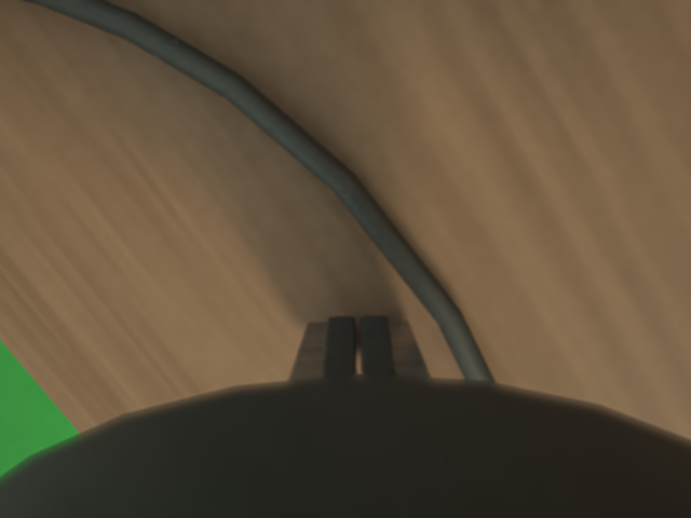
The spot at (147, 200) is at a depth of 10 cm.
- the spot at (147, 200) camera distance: 10 cm.
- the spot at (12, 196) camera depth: 10.9 cm.
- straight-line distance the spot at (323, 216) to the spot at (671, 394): 6.9 cm.
